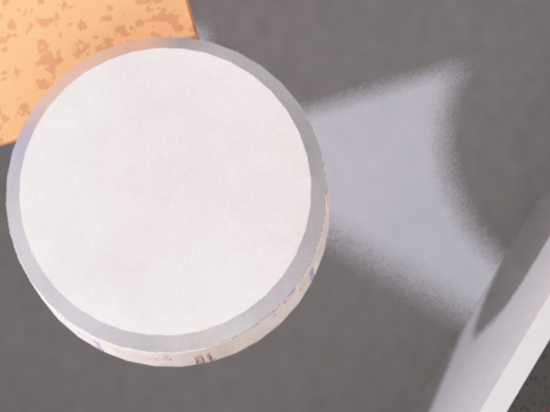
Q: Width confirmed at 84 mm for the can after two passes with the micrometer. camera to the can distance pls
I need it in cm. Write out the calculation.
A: Physical size = 8.4 cm (your figure)
Endpoints: (9, 226), (325, 177)
Apparent size = √((325 - 9)² + (226 - 177)²) = 320 px
Focal length ≈ 3550 px
Depth = focal length × physical size / apparent size = 3550 × 8.4 / 320 = 93.2 cm
